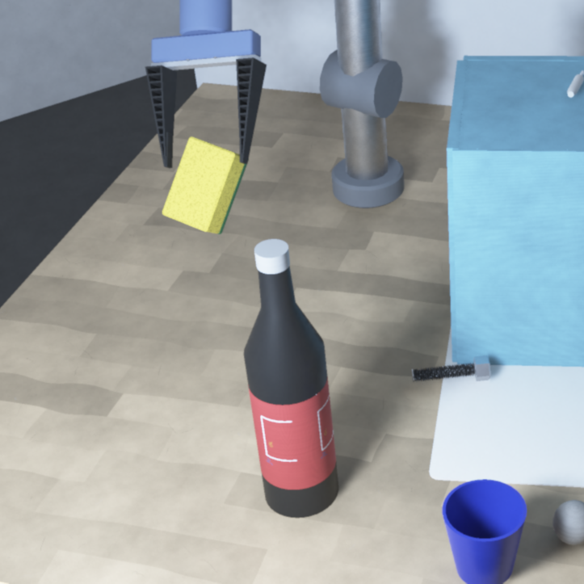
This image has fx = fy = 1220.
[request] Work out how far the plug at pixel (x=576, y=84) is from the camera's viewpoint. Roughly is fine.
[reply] The camera is separated from the plug at pixel (x=576, y=84) by 53 inches.
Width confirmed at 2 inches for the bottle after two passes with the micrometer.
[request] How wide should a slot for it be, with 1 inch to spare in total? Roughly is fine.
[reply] That would be 3 inches.
